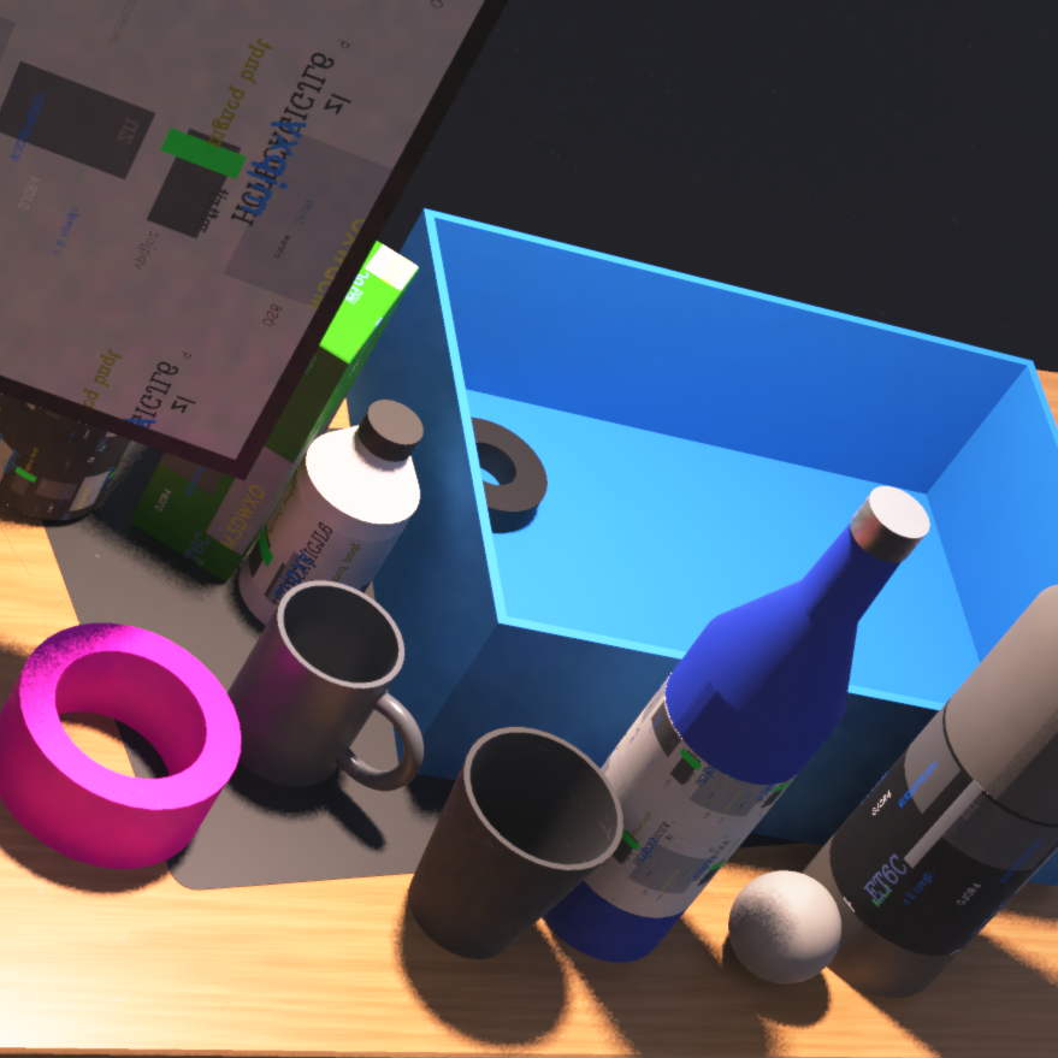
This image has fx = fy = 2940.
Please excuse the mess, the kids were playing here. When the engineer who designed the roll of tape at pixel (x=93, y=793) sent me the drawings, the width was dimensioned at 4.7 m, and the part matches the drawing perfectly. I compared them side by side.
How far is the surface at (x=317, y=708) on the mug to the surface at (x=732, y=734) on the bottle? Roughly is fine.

0.2 m

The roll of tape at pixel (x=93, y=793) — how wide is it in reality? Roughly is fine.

I think there's been a mix-up: it looks like 0.1 m, not 4.7 m.

